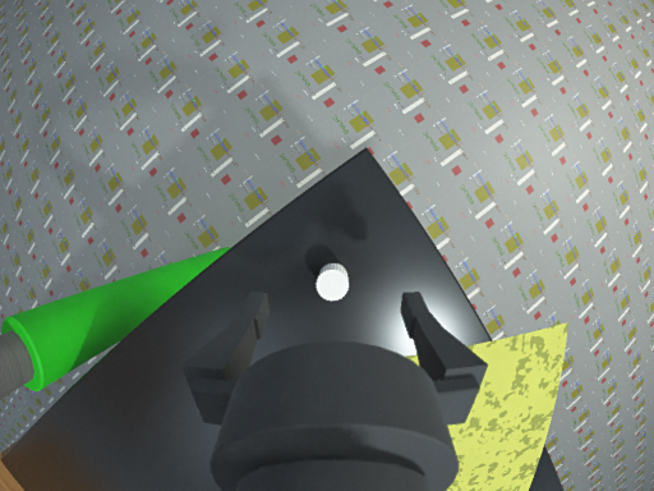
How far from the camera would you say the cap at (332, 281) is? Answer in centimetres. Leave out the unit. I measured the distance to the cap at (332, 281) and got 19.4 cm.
19.4
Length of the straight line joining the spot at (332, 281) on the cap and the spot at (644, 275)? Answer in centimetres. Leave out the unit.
166.5
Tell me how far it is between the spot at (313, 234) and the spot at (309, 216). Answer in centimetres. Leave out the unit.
1.3
